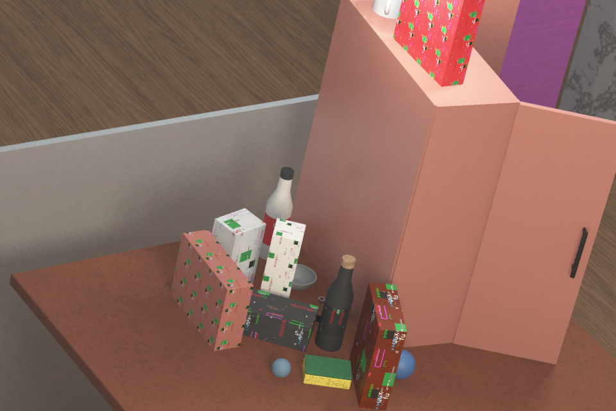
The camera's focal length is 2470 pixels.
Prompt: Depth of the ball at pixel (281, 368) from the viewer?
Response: About 17.5 ft.

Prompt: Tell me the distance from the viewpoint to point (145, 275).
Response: About 18.3 ft.

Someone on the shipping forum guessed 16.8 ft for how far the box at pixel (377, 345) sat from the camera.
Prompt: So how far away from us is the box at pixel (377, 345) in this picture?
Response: About 17.1 ft.

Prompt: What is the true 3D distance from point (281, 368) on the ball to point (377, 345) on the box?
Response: About 0.8 ft.

